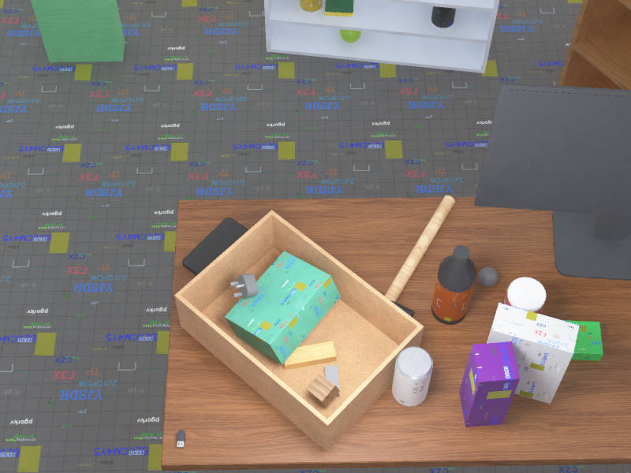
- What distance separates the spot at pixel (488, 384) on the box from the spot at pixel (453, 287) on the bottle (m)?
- 0.22 metres
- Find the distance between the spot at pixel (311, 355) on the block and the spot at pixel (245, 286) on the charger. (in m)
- 0.18 metres
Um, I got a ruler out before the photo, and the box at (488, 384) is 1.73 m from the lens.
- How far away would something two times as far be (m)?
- 3.46 metres
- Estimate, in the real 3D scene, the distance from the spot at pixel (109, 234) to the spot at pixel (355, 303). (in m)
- 1.29 metres
